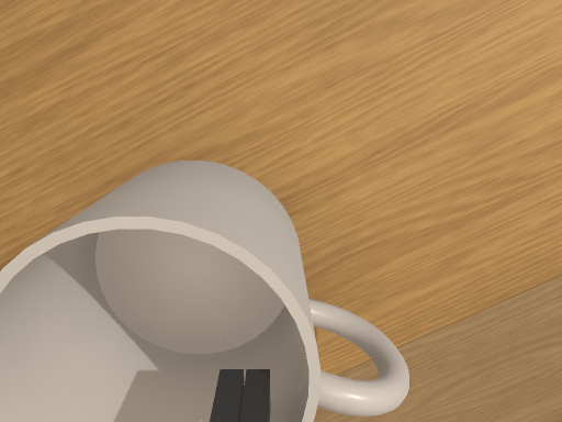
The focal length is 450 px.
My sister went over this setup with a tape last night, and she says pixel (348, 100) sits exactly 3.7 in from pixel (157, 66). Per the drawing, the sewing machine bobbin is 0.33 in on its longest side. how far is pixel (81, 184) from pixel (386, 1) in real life 6.9 in
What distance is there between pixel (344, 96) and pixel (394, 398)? 5.4 in
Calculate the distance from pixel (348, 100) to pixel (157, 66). 3.7 in
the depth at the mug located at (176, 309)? 9.7 in
